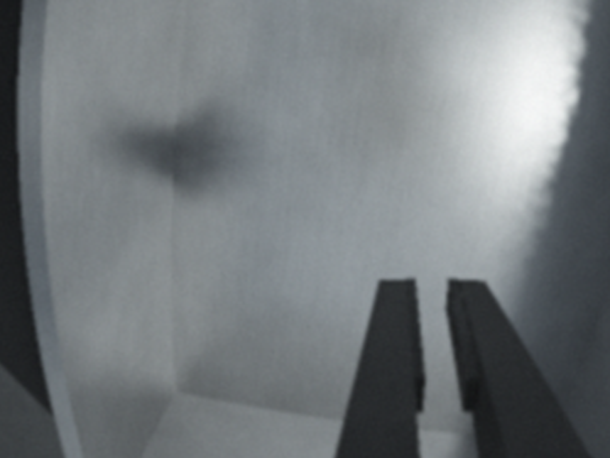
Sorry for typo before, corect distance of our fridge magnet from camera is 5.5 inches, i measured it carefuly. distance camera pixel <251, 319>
approximately 8.3 inches
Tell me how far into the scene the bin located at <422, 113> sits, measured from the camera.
approximately 6.8 inches
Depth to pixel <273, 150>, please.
approximately 7.3 inches
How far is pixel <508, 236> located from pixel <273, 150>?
approximately 3.6 inches
